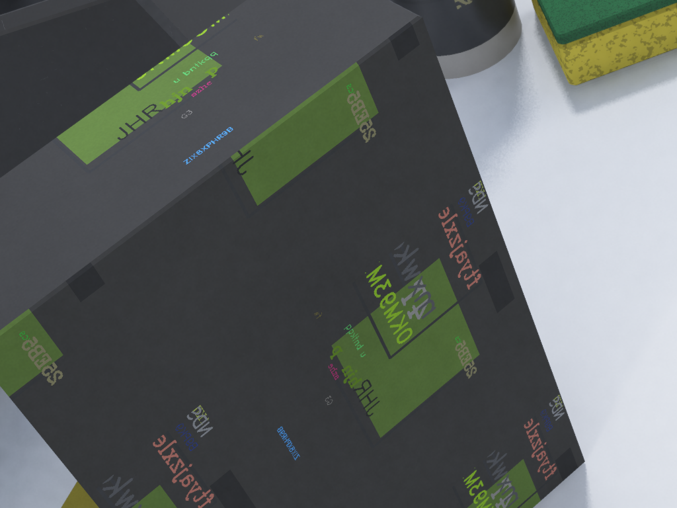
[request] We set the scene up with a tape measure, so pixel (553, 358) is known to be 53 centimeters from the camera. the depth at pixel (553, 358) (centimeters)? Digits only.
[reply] 53
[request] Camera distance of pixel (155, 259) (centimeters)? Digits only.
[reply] 34.2
